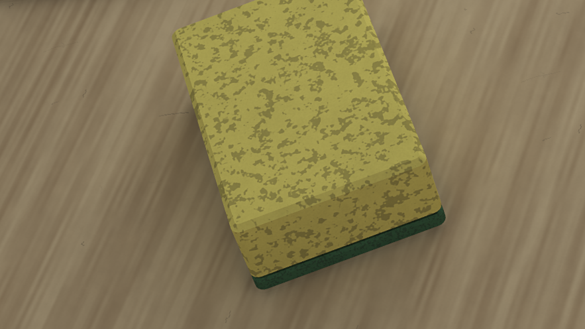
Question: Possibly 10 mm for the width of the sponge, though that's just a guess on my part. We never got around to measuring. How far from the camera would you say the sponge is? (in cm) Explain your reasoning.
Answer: Actual span ≈ 7.0 cm
Edges: (211, 163), (399, 93)
Span in pixels = √((399 − 211)² + (163 − 93)²) = 201 px
Focal length ≈ 2310 px
Distance = focal length × actual span / span in pixels = 2310 × 7.0 / 201 = 80.4 cm
